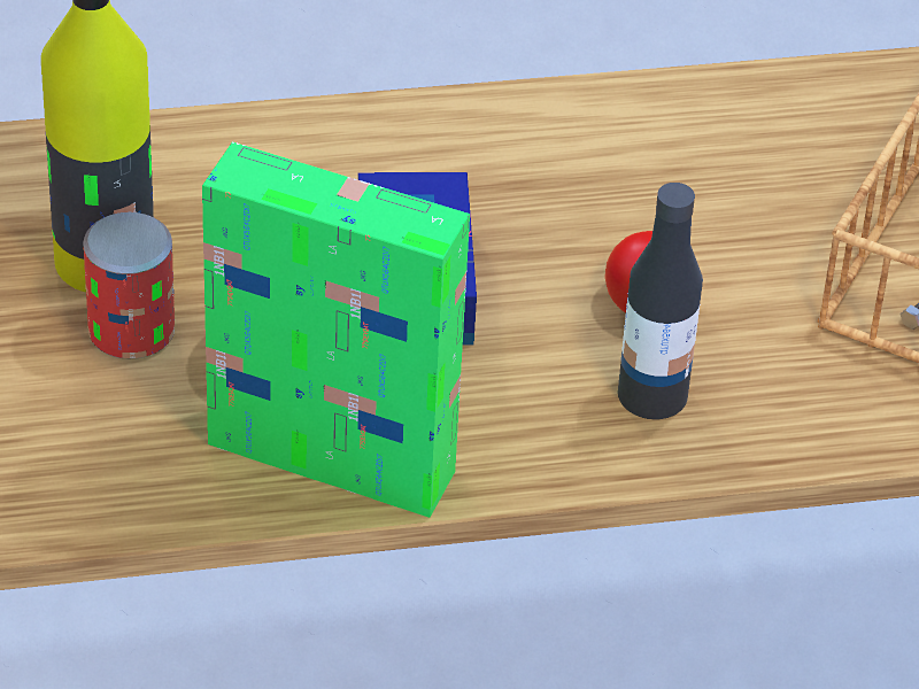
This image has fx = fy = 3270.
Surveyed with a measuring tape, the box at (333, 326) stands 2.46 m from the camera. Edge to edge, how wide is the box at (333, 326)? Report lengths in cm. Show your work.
Distance = 246.0 cm, as given
Edge pixels: (206, 322), (462, 337)
Size in the image = √((462 - 206)² + (337 - 322)²) = 256 px
True size = distance × size in the image / focal length = 246.0 × 256 / 3270 = 19.3 cm
